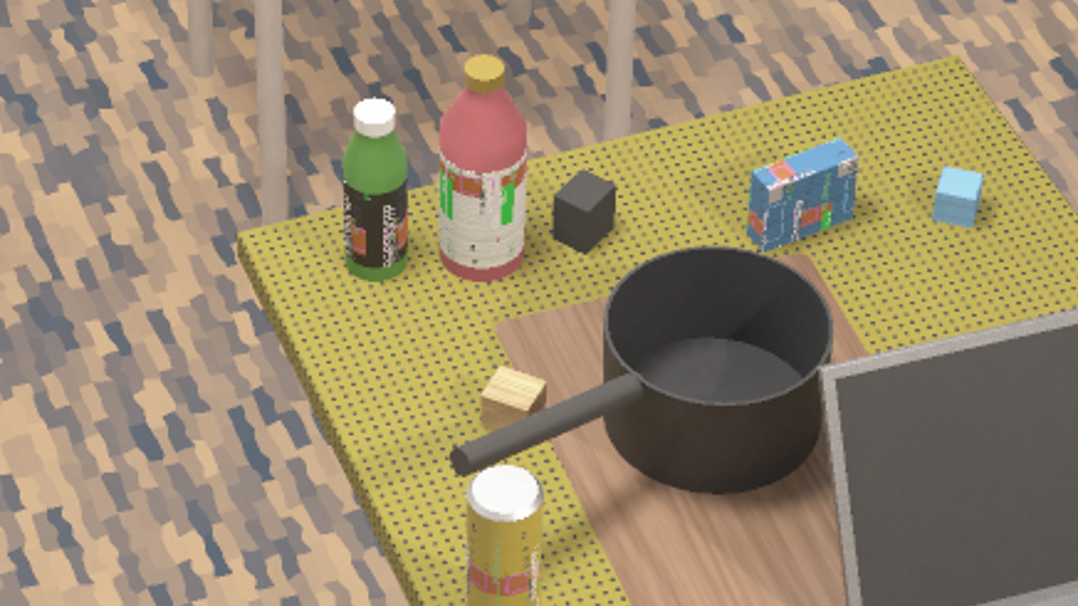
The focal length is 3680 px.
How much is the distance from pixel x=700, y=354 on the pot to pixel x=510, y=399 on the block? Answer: 0.17 metres
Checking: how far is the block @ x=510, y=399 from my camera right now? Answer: 2.73 metres
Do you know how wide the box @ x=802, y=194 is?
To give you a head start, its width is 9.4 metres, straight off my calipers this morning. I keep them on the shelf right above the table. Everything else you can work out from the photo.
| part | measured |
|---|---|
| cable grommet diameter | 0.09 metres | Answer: That 9.4 metres doesn't fit this picture. I'd estimate 0.09 metres.
